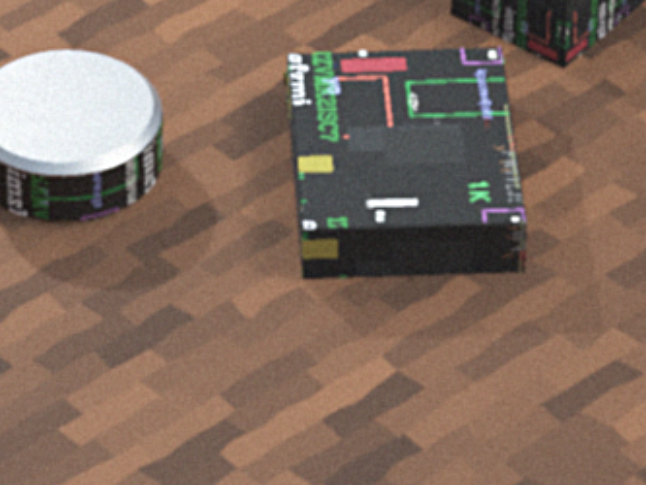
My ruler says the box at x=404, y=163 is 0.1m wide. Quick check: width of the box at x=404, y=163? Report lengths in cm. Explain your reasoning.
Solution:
Actual size ~ 10.0 cm (given)
So the width is 10.0 cm.
